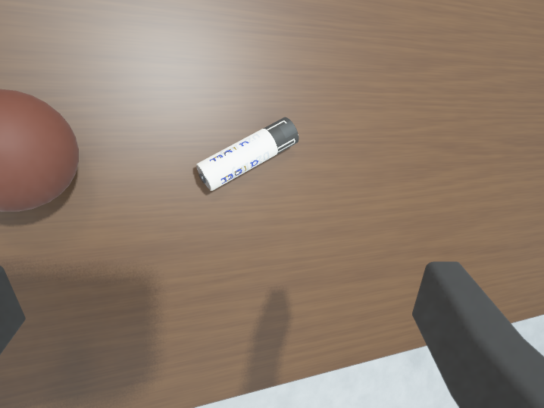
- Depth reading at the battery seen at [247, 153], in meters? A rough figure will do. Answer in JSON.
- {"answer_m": 0.17}
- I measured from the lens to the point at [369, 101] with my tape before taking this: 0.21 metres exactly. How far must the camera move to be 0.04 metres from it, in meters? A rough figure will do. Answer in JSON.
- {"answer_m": 0.17}
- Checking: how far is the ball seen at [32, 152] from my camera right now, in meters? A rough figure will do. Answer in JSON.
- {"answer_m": 0.12}
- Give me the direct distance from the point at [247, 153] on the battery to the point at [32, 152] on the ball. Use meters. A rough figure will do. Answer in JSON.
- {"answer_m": 0.08}
